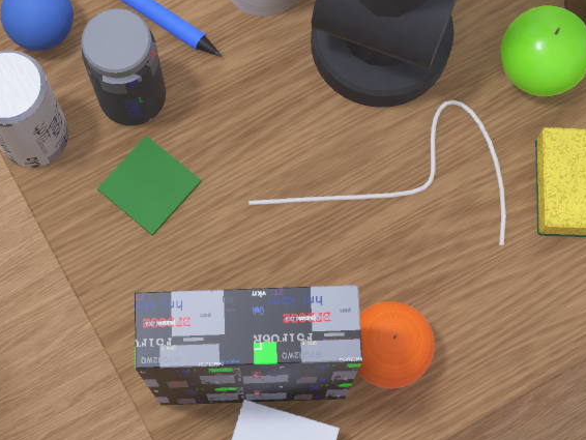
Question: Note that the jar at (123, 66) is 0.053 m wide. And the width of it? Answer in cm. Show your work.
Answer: Real size = 5.3 cm (as stated)
So the width is 5.3 cm.
